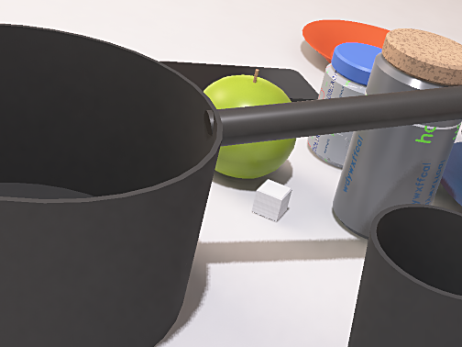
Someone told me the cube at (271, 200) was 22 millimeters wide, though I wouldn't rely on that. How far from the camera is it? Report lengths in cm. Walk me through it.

Real size ~ 2.4 cm
Edge pixels: (256, 194), (287, 206)
Size in pixels = sqrt((287 - 256)**2 + (206 - 194)**2) = 33 px
Focal length ~ 790 px
Distance from the camera = focal length * real size / size in pixels = 790 * 2.4 / 33 = 57.5 cm
